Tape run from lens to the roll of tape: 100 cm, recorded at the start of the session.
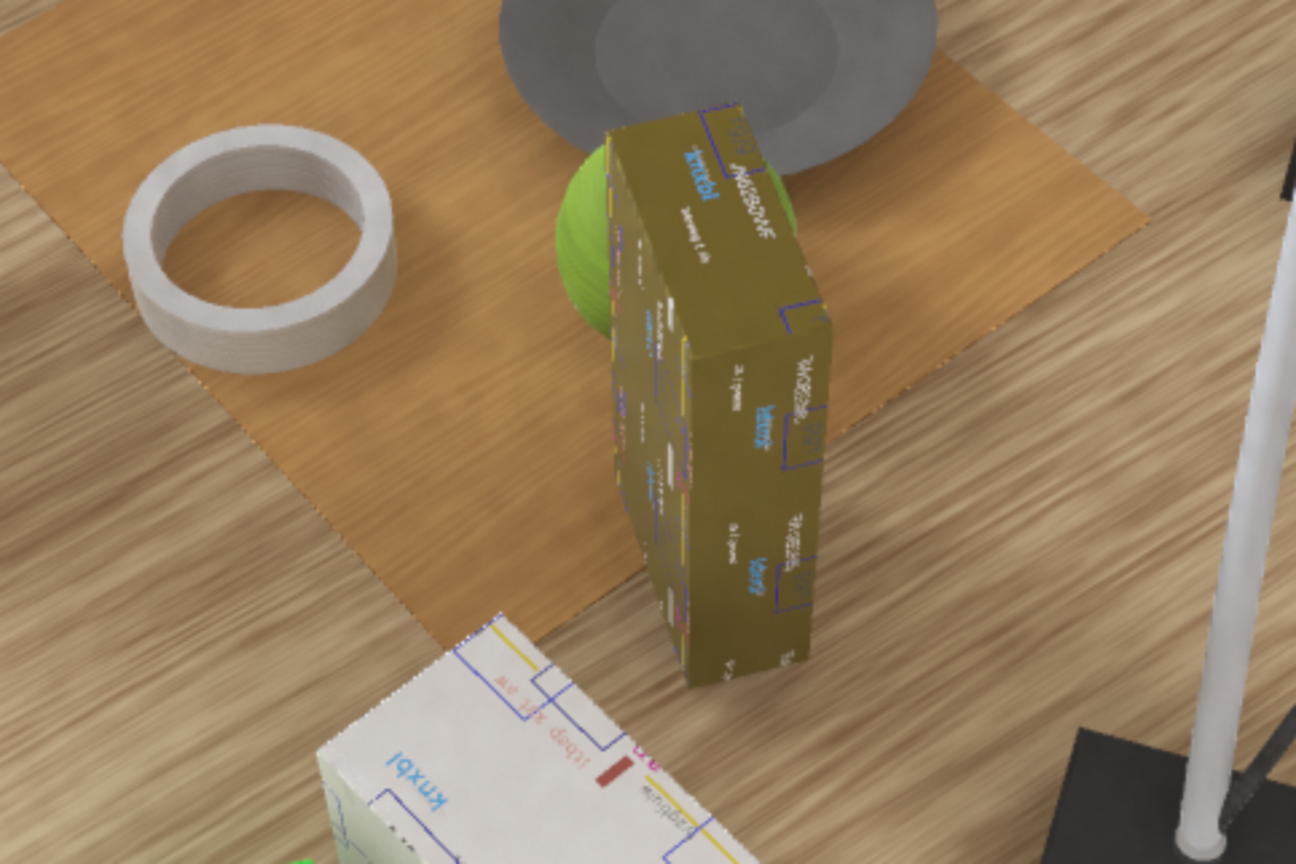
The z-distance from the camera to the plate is 104 cm.
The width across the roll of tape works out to 10 cm.
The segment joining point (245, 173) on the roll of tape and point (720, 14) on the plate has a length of 19 cm.
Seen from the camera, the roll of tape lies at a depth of 100 cm.
